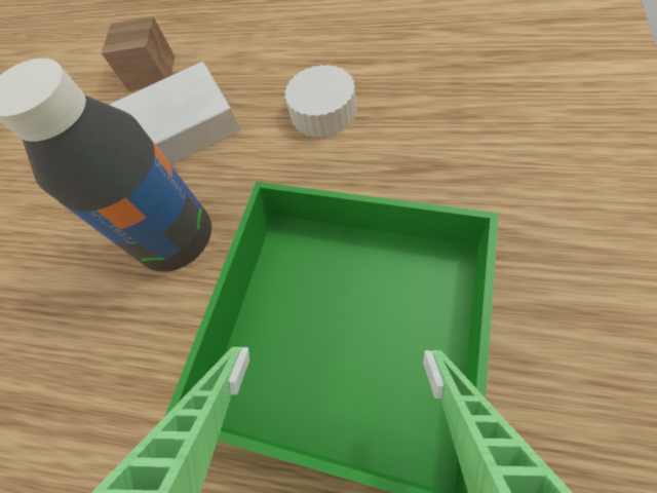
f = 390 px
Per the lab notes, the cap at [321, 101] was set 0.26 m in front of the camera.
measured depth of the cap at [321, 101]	0.26 m
